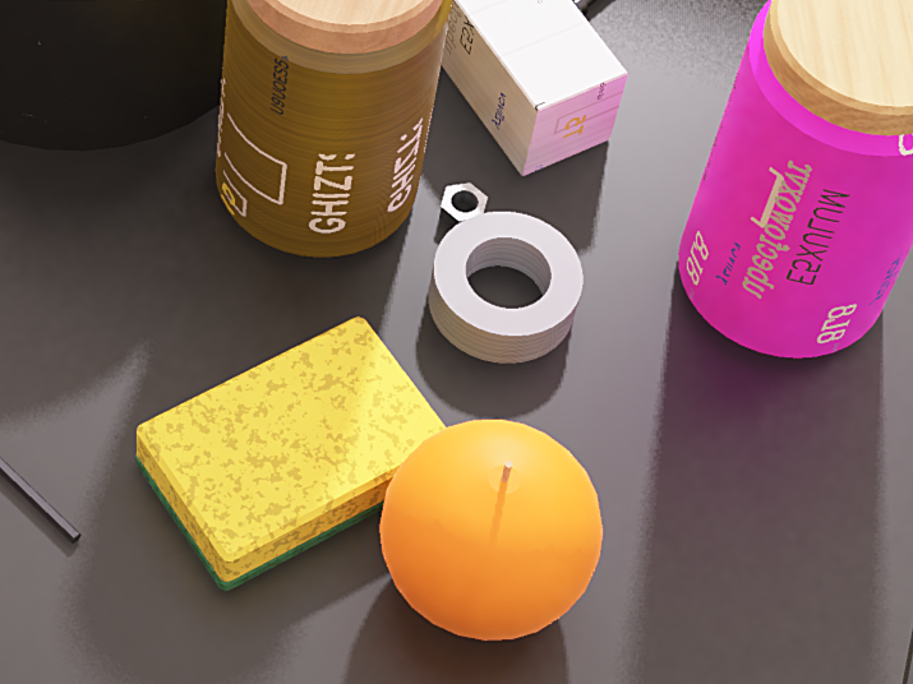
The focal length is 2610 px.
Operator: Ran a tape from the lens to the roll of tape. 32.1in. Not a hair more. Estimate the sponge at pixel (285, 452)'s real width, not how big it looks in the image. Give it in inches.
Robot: 2.2
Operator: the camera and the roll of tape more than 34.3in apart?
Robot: No.
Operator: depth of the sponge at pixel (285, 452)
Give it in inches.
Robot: 29.9
